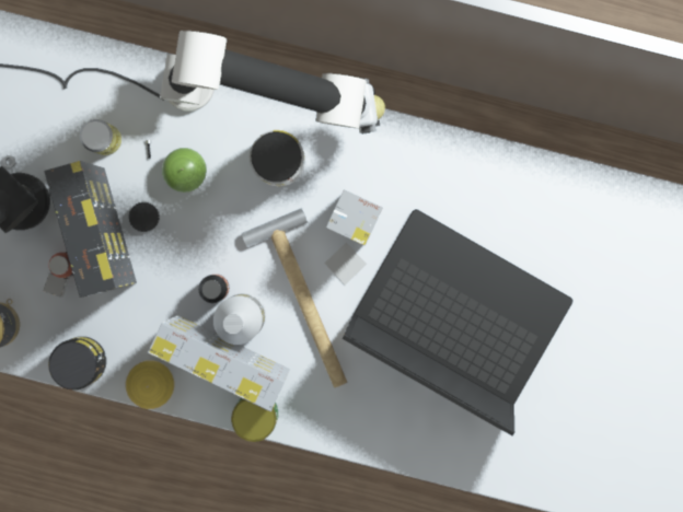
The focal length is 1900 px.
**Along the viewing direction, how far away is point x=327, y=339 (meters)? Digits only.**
3.17

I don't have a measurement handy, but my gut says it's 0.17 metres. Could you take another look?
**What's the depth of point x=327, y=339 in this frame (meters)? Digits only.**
3.17

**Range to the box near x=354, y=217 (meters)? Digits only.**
2.99

